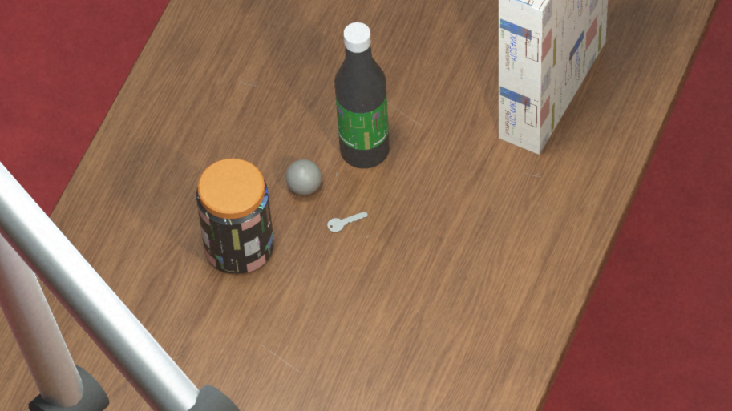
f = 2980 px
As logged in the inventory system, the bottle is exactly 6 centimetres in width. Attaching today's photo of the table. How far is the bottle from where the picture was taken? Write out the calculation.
Physical size = 6.0 cm (your figure)
Opposite edges: (336, 97), (385, 93)
Size in the image = sqrt((385 - 336)^2 + (97 - 93)^2) = 49 px
Distance = focal length * physical size / size in the image = 2980 * 6.0 / 49 = 364.9 cm
